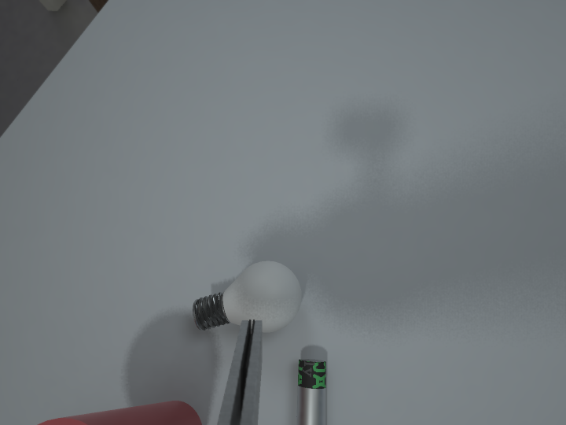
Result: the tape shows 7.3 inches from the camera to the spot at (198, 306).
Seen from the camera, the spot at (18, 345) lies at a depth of 9.2 inches.
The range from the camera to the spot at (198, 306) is 7.3 inches.
